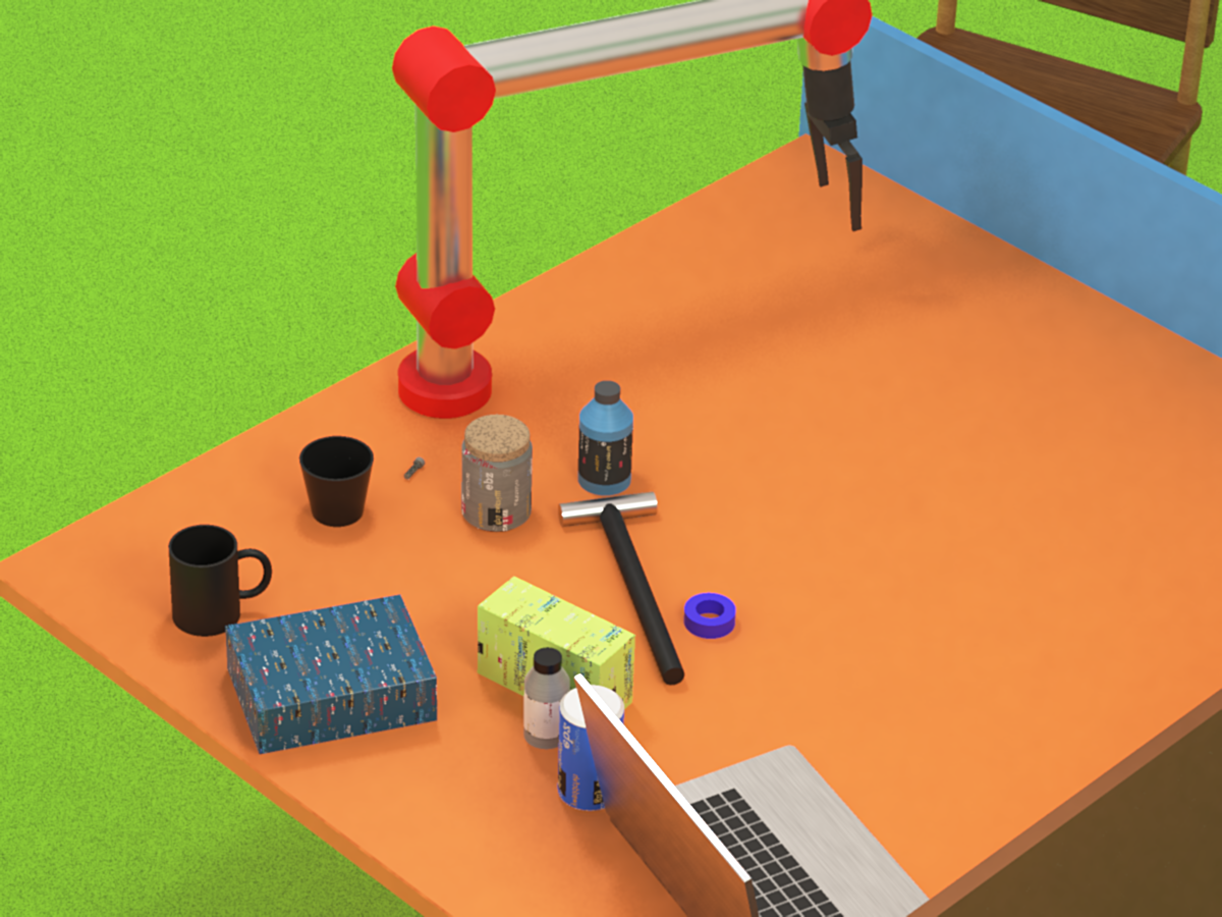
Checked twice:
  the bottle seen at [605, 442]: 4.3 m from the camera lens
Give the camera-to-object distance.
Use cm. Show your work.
Distance = 430.0 cm (as stated)
No estimate is needed, so the answer is 430.0 cm.
